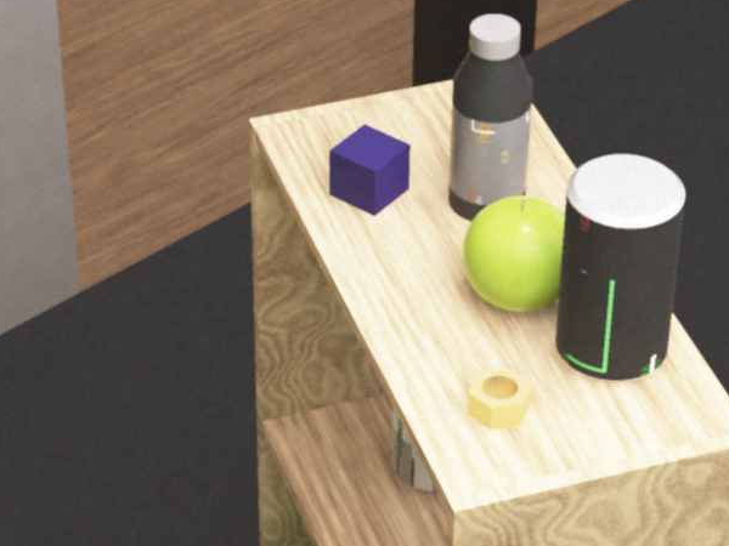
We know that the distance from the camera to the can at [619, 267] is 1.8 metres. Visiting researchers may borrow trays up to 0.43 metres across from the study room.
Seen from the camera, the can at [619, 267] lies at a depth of 1.8 metres.
